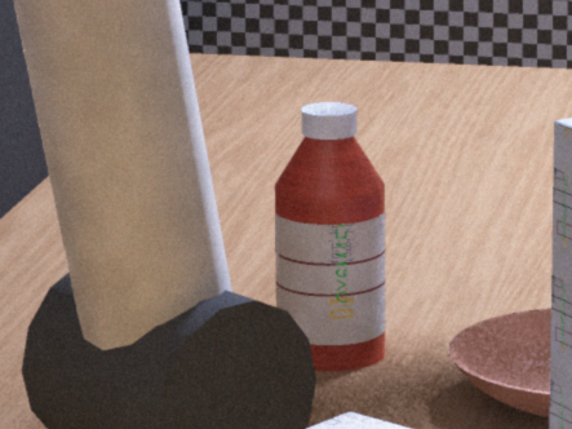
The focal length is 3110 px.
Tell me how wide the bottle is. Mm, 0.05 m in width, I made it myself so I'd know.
0.05 m.
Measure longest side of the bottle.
0.12 m.
